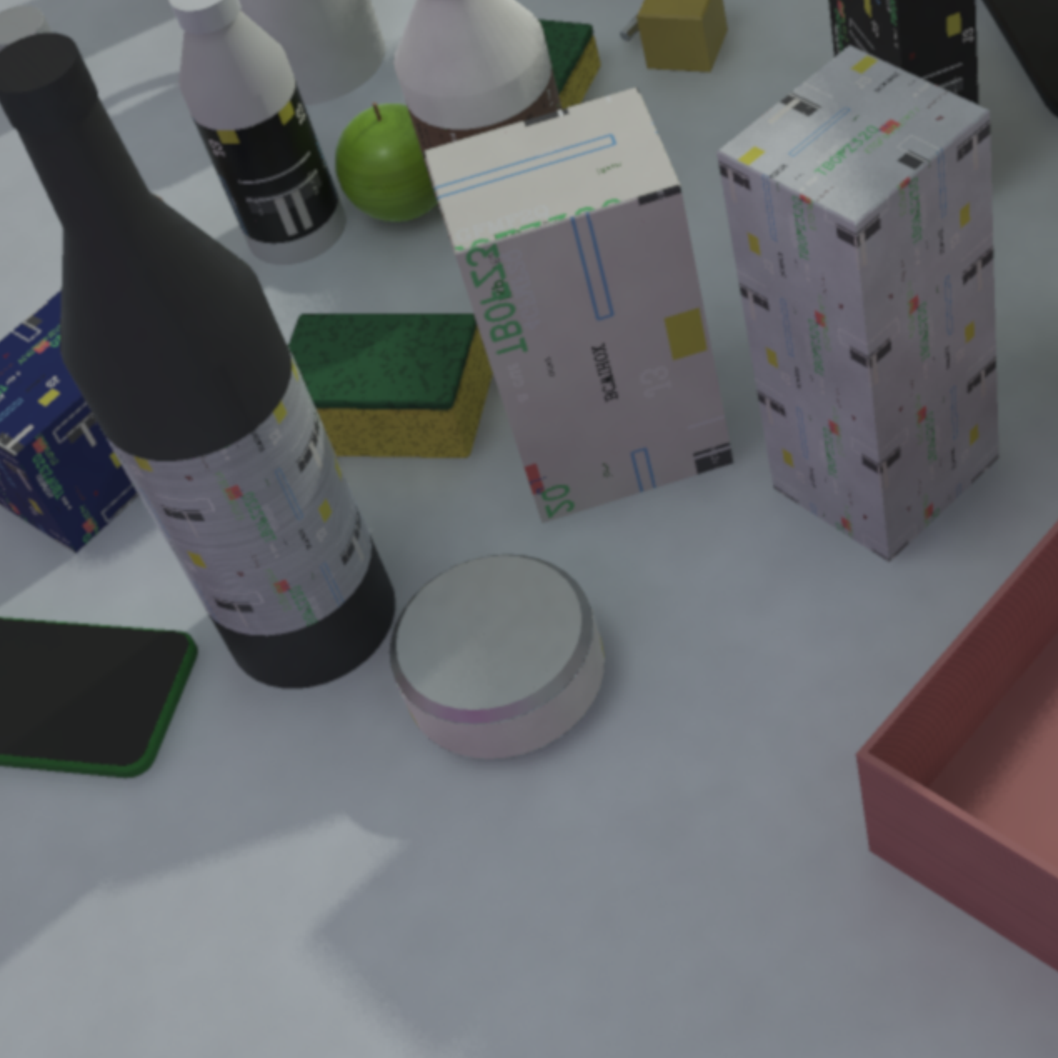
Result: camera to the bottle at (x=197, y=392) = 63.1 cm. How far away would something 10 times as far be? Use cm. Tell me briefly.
That comes to 631 cm.
